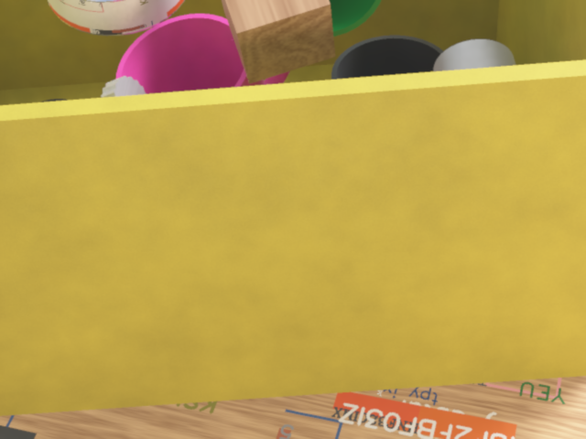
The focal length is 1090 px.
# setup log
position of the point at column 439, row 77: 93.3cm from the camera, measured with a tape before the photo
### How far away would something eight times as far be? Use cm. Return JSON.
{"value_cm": 746.4}

